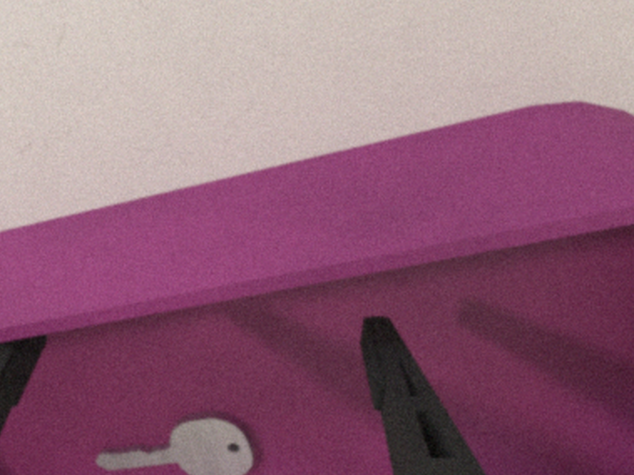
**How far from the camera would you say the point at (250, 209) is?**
12 cm

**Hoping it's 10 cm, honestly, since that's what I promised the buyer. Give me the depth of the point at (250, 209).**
12 cm

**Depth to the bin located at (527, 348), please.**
17 cm

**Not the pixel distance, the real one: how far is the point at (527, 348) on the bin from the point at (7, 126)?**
16 cm

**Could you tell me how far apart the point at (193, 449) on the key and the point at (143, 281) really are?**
10 cm

